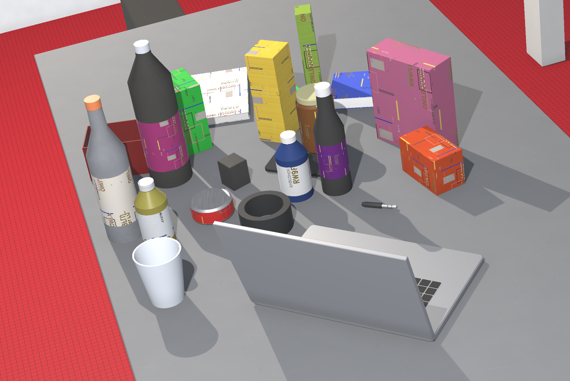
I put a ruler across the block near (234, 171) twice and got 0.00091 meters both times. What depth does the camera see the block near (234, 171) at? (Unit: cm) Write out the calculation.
0.00091 meters can't be right, so I'll go by the picture.
Real span ≈ 5.8 cm
Endpoints: (220, 174), (247, 168)
Span in the image = √((247 - 220)² + (174 - 168)²) = 28 px
Focal length ≈ 1320 px
Depth = focal length × real span / span in the image = 1320 × 5.8 / 28 = 273.4 cm
